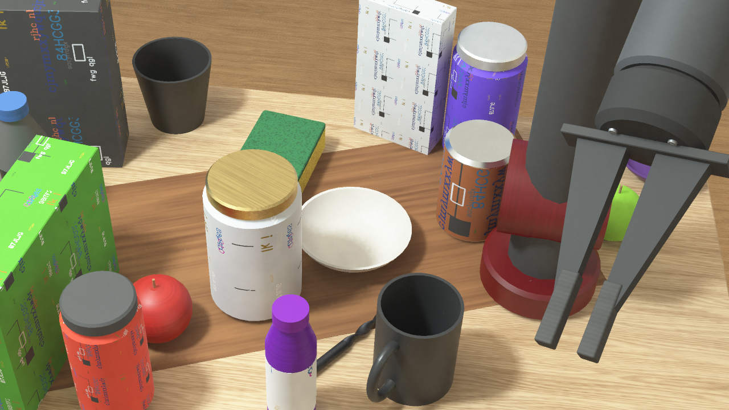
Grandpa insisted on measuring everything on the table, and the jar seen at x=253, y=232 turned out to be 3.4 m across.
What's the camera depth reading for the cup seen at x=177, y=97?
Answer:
It's about 46.3 in away.
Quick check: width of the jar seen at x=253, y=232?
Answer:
I think there's been a mix-up: it looks like 3.4 in, not 3.4 m.
